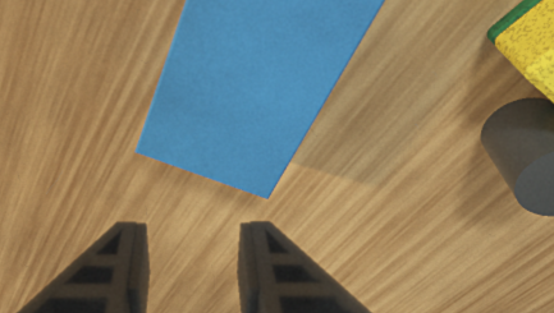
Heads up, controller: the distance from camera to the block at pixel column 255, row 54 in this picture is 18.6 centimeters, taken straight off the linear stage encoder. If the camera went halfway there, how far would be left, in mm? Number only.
93
